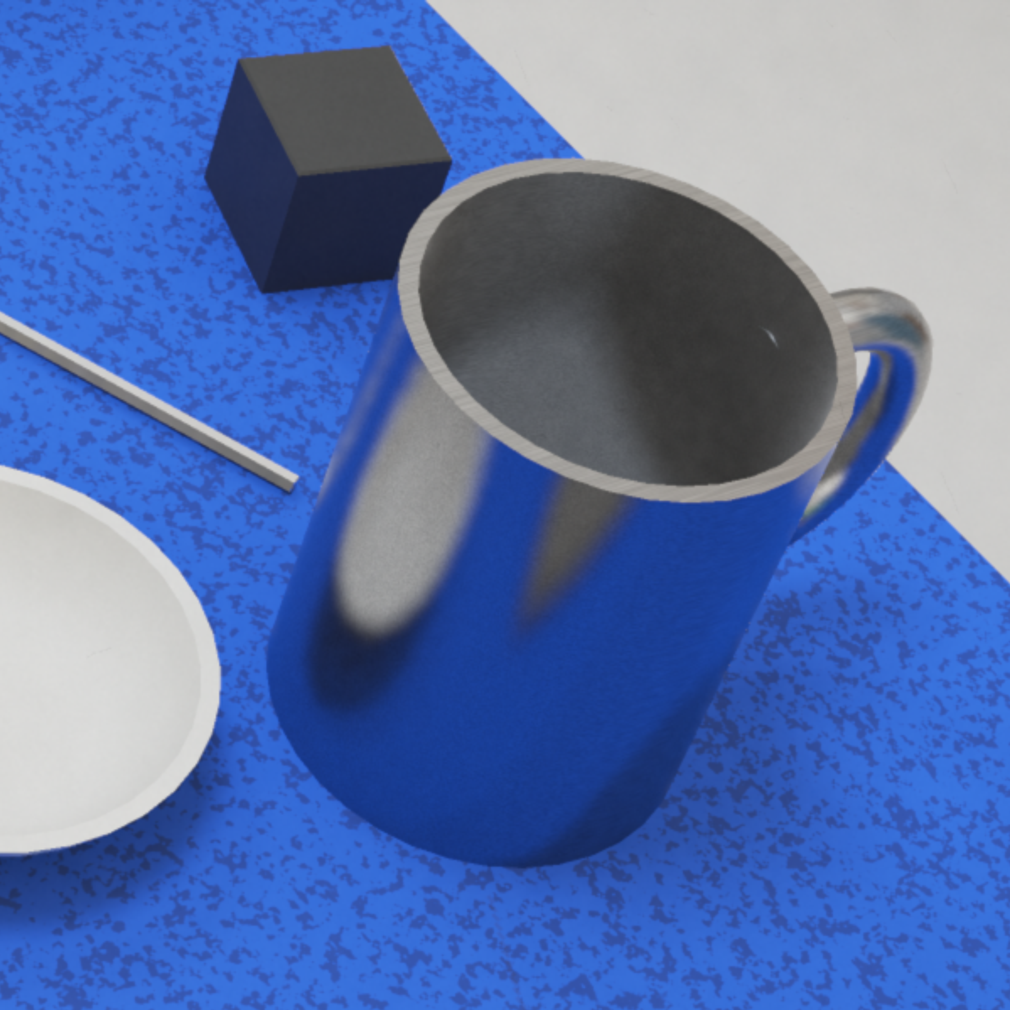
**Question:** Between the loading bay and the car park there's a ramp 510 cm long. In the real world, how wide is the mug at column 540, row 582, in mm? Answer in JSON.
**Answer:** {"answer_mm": 67}

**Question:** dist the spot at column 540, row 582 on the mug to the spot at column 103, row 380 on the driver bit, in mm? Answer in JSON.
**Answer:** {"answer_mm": 120}

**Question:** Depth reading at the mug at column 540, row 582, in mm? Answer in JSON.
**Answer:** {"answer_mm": 552}

